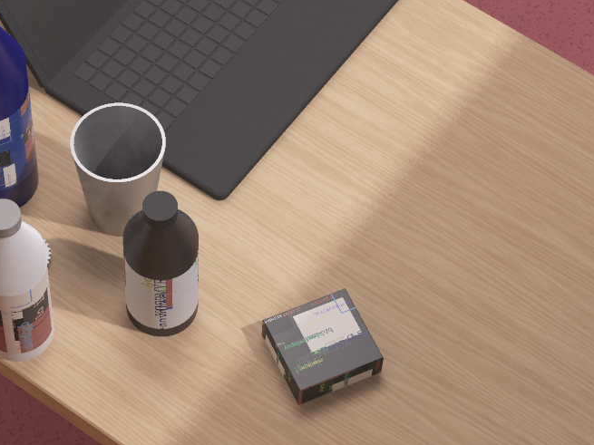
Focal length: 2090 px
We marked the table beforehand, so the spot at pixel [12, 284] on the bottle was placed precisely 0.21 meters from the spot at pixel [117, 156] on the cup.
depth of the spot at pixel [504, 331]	1.75 meters
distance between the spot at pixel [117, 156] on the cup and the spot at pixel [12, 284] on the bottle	0.21 meters
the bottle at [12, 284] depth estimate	1.61 meters
